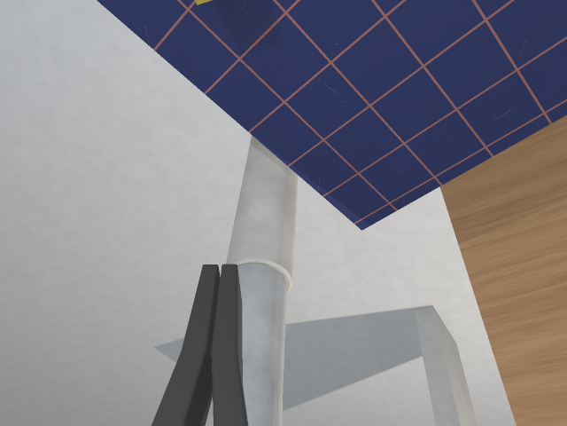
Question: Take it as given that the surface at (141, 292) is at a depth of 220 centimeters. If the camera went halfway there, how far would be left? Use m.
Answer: 1.1

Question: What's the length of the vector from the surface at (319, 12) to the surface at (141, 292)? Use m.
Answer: 2.09

